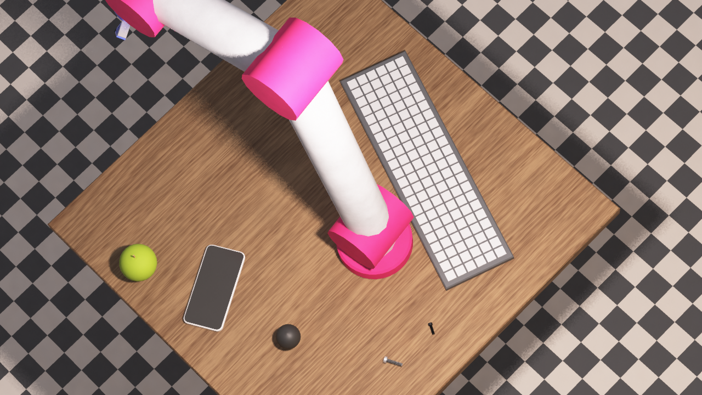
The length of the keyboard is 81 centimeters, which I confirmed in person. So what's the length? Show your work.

True size ≈ 81.0 cm (given)
There's nothing to calculate: the length is 81.0 cm.
